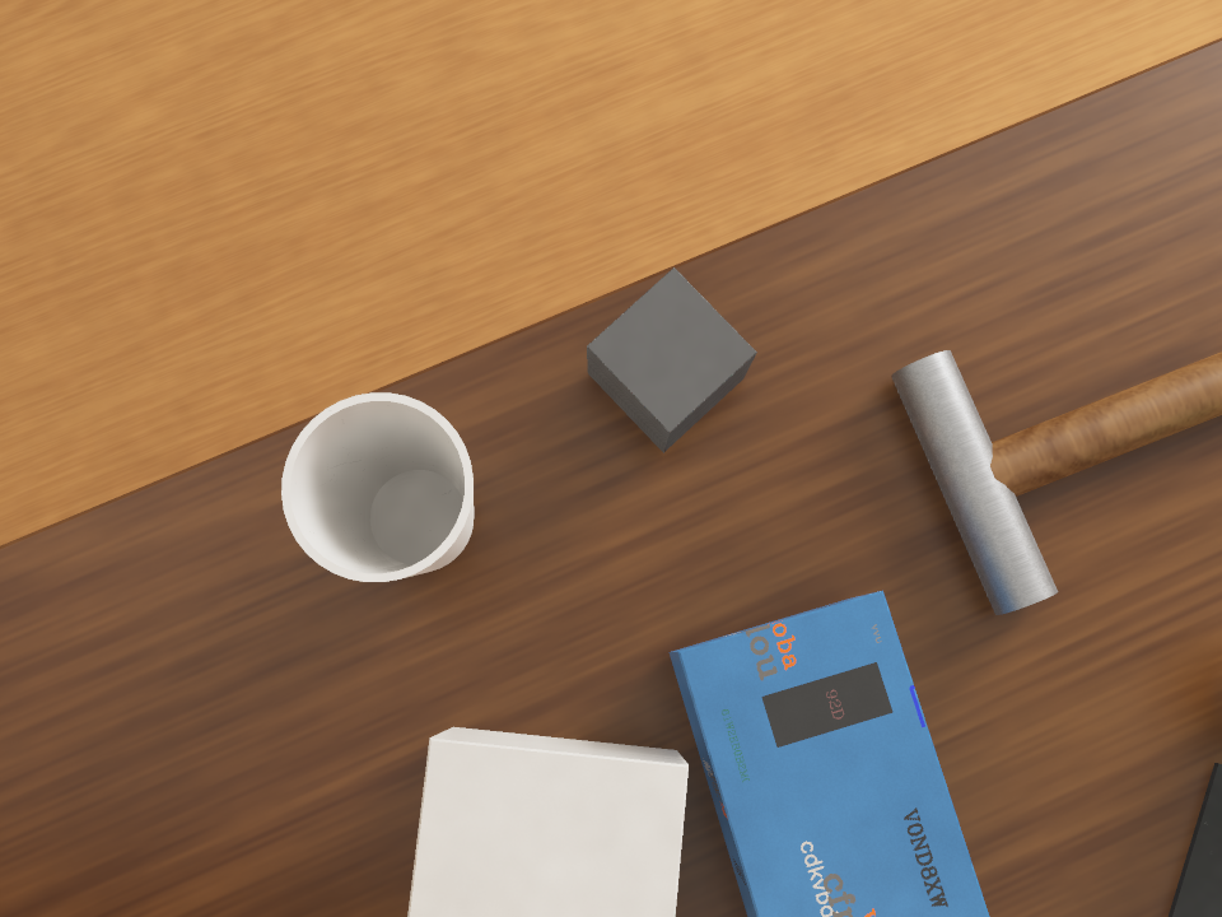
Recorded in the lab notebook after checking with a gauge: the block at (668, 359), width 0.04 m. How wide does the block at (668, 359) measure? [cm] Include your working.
Real span = 4.0 cm (given)
Answer: 4.0 cm
